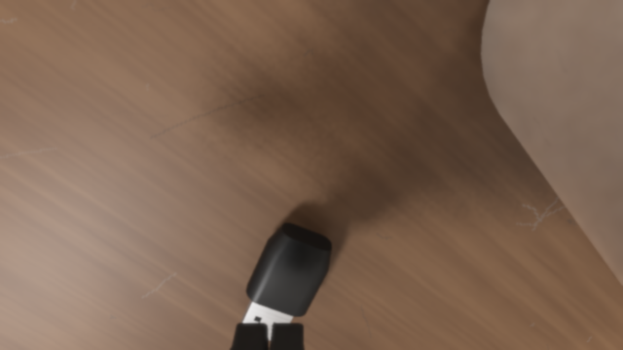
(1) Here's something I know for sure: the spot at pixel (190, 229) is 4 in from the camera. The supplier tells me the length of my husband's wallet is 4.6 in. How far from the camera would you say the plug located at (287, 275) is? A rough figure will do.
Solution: The camera is 4 in from the plug located at (287, 275).
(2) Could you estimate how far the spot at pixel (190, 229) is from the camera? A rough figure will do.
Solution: The stated value is 4 in.
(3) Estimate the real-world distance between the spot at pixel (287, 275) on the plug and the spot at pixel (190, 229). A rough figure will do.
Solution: Straight line: 1 in.
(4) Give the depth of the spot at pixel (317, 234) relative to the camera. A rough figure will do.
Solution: It's 4 in away.
